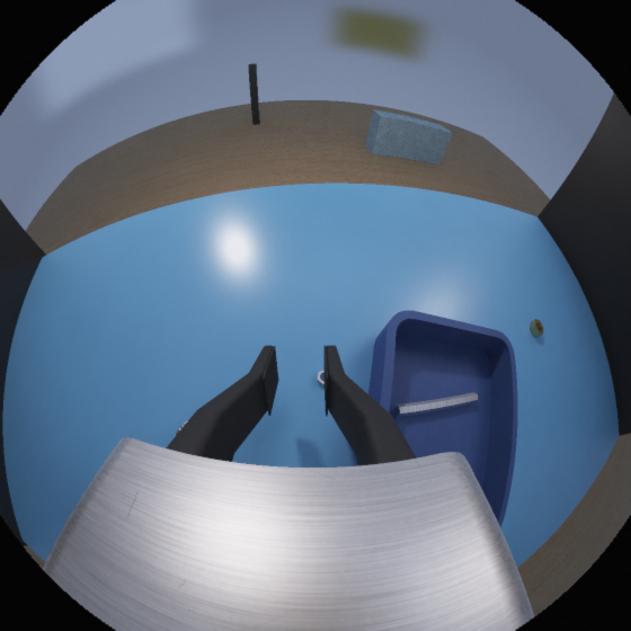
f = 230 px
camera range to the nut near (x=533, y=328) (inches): 7.5
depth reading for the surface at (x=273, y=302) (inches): 7.6
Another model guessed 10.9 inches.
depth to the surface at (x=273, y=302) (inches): 7.6
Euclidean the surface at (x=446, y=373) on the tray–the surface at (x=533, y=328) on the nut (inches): 6.1
